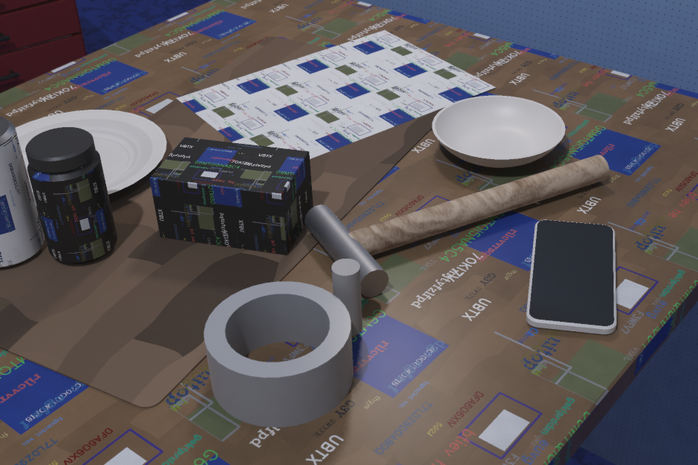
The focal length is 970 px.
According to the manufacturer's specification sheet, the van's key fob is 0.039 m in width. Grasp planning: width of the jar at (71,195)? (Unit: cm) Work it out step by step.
Depth: about 82.6 cm
Edge pixels: (36, 203), (106, 188)
Span in pixels = sqrt((106 - 36)^2 + (203 - 188)^2) = 72 px
True span = depth * span in pixels / focal length = 82.6 * 72 / 970 = 6.1 cm
